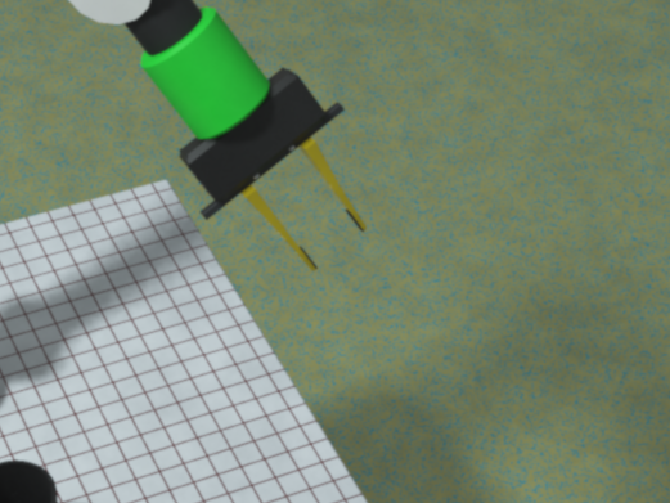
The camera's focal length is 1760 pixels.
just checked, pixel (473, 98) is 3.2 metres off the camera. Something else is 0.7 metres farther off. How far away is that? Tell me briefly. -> That would be 3.9 metres.
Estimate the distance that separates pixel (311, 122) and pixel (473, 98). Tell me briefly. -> I get 1.91 metres.
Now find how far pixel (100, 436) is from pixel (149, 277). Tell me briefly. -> 0.21 metres
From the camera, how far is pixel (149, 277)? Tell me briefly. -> That's 1.69 metres.
